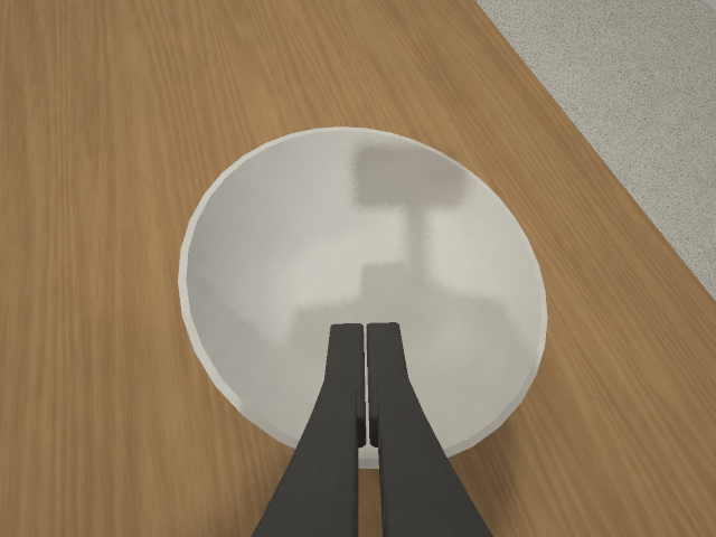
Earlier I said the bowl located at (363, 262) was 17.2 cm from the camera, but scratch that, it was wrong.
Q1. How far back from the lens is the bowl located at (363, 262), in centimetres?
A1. 20.2 cm.

